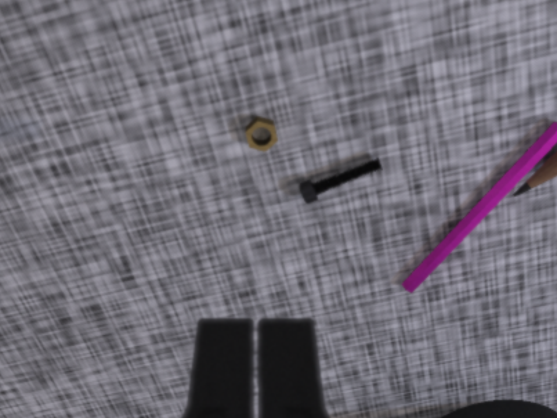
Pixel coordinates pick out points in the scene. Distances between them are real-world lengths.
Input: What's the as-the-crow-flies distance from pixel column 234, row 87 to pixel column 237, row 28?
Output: In the real scene, pixel column 234, row 87 and pixel column 237, row 28 are separated by 0.7 in, point to point.
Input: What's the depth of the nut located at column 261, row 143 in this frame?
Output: The nut located at column 261, row 143 has a depth from the camera of 8.1 in.
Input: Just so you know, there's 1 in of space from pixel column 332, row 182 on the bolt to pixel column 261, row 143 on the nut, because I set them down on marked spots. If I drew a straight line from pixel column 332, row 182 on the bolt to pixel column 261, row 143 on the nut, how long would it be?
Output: Measured in 3D, the distance from pixel column 332, row 182 on the bolt to pixel column 261, row 143 on the nut is 1 in.
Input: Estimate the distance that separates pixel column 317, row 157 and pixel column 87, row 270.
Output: As the crow flies, pixel column 317, row 157 to pixel column 87, row 270 is 3.5 in.
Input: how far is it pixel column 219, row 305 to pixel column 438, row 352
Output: Straight-line distance, pixel column 219, row 305 to pixel column 438, row 352: 3.4 in.
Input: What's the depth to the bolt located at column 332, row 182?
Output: The bolt located at column 332, row 182 is at a depth of 7.7 in.
